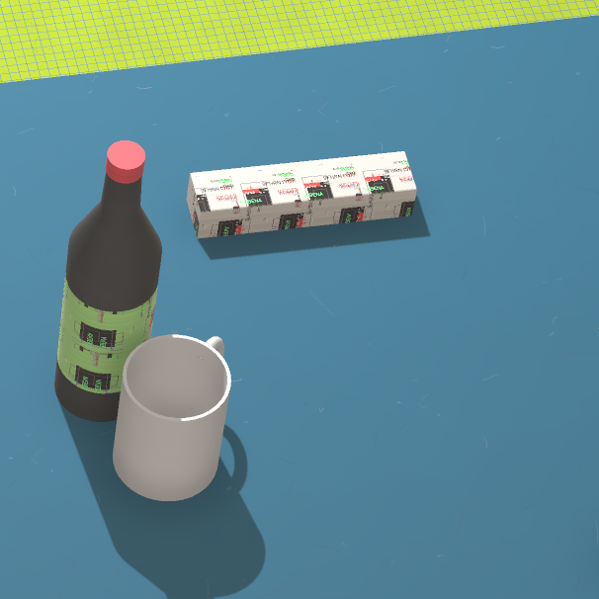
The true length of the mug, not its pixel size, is 0.14 metres.
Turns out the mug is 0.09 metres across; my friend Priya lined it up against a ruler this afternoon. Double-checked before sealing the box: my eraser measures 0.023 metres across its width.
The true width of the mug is 0.09 metres.
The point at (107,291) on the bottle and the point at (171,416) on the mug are 0.19 metres apart.
